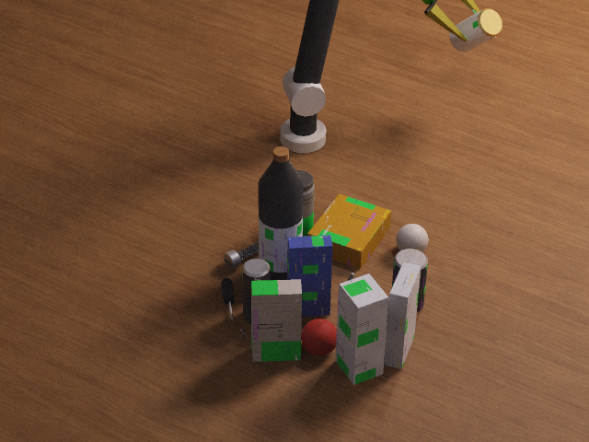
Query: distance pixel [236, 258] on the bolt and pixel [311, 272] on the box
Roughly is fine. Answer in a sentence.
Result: My estimate is 0.2 m.
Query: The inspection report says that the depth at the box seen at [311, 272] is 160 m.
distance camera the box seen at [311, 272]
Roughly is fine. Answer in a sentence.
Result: That 160 m doesn't fit this picture. I'd estimate 2.7 m.
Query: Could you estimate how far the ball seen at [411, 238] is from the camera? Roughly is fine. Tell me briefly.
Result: Looks like 2.9 m.
